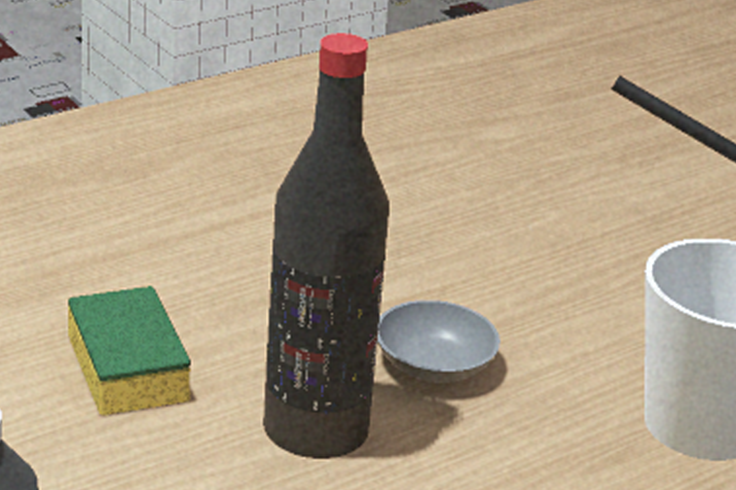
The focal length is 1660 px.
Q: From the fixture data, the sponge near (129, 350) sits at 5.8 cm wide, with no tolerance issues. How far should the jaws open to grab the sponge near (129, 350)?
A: 5.8 cm
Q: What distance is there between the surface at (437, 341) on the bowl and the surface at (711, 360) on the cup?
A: It comes to 33.9 cm.
